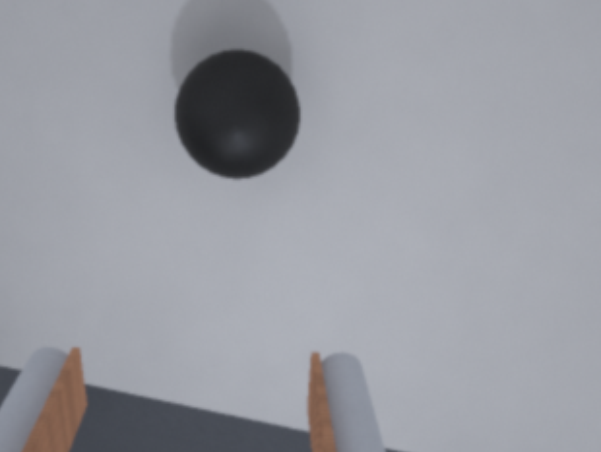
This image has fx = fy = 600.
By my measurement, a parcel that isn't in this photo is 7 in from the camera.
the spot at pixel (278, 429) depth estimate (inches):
35
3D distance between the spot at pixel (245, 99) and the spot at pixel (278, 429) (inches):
27
